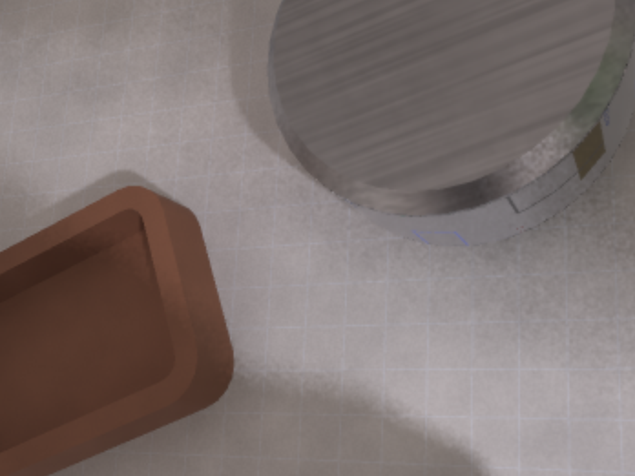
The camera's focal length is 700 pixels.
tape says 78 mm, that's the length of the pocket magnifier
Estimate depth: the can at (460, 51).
148 mm.
